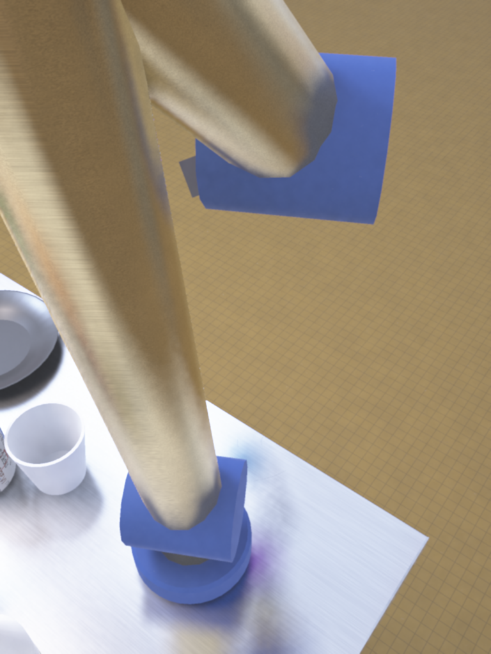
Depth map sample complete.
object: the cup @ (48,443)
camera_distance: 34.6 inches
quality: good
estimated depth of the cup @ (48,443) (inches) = 34.6
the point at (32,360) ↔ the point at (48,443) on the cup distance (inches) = 6.4
